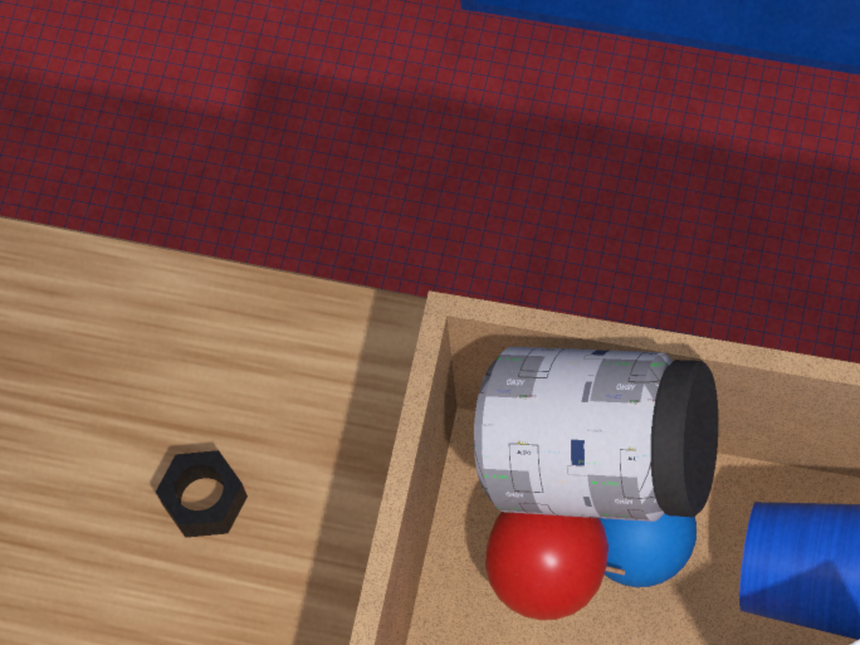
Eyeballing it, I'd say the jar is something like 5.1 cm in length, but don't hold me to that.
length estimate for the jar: 11.2 cm
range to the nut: 109.6 cm
